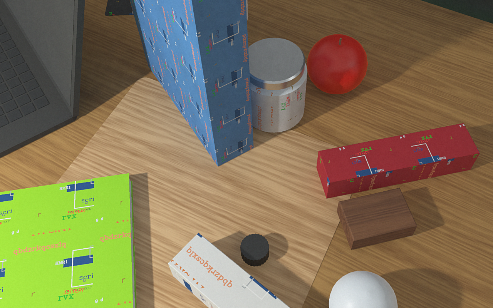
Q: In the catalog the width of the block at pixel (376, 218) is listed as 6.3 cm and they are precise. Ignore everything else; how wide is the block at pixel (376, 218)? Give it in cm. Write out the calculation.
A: Physical span = 6.3 cm (your figure)
There's nothing to calculate: the width is 6.3 cm.
